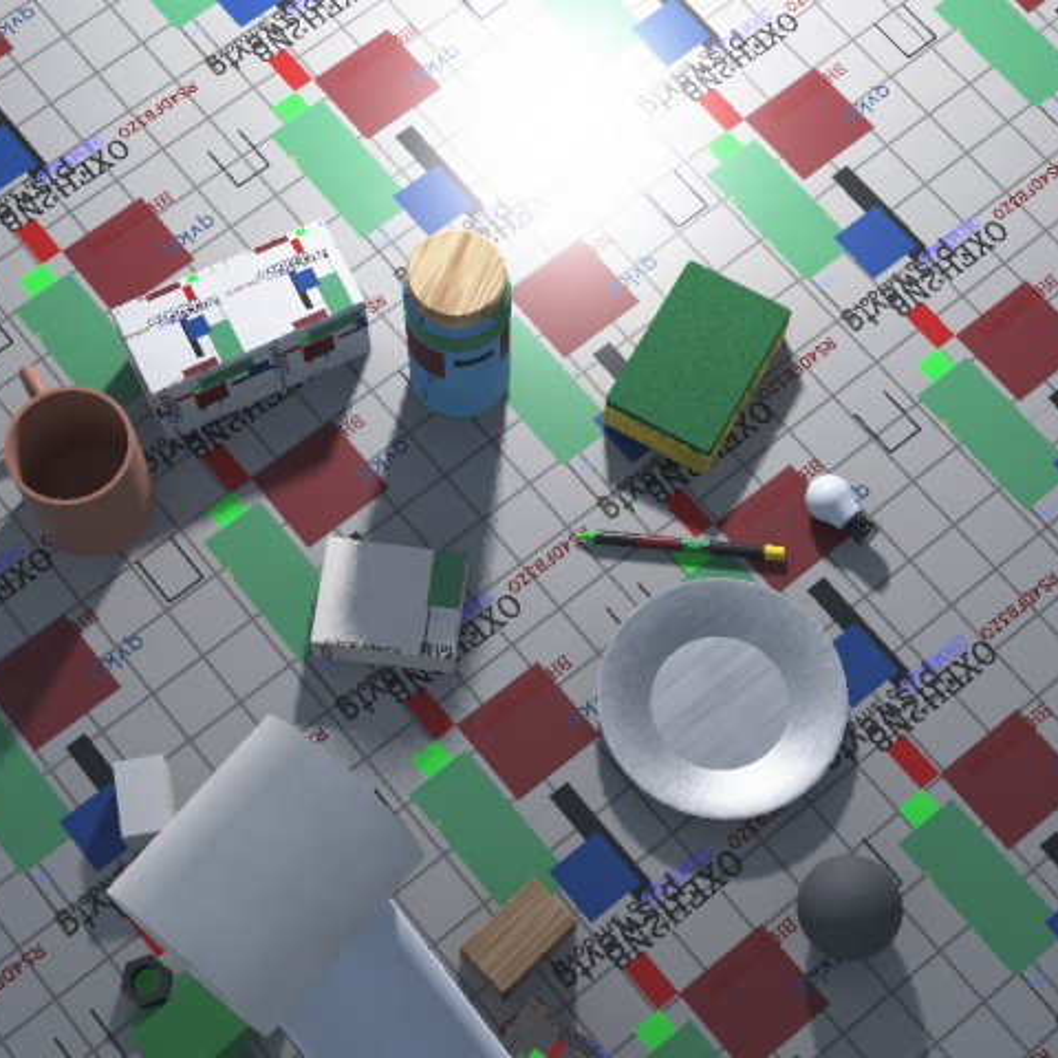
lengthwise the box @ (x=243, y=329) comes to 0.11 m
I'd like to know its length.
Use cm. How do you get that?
Physical size = 11.0 cm (as stated)
No estimate is needed, so the answer is 11.0 cm.
